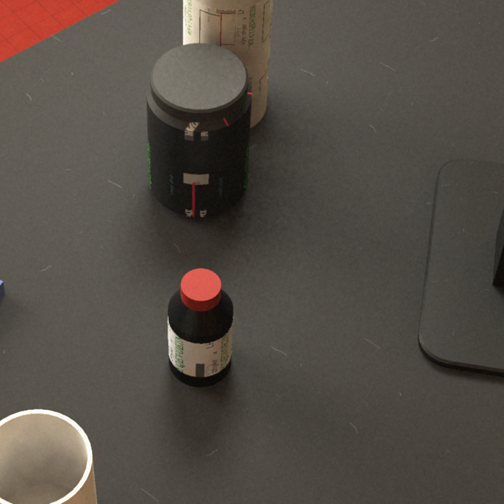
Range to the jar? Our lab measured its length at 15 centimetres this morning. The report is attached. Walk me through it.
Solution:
Physical size ~ 15.0 cm, as given
Edge pixels: (199, 43), (199, 216)
Size in the image = 216 - 43 = 173 px
Focal length ~ 1450 px
Distance from the camera = focal length * physical size / size in the image = 1450 * 15.0 / 173 = 125.7 cm
